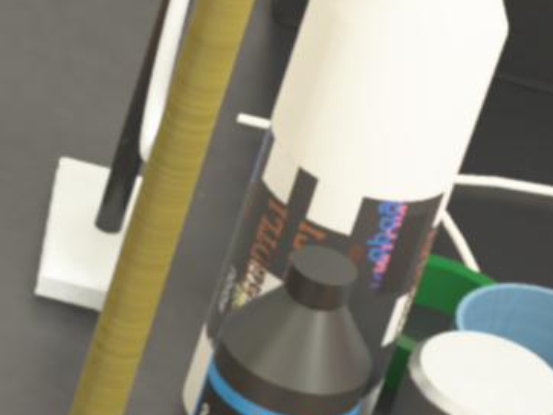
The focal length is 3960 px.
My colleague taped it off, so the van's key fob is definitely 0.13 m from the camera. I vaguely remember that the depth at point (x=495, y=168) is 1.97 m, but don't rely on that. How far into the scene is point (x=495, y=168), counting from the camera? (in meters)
2.14 m

